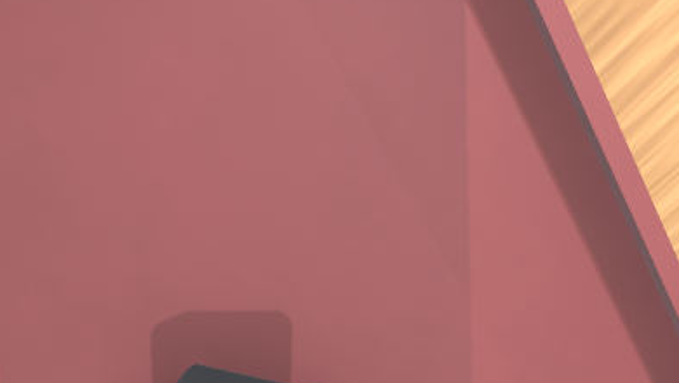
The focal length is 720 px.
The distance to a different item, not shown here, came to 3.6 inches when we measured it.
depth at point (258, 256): 7.7 inches.
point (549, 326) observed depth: 7.4 inches.
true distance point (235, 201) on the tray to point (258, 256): 0.6 inches.
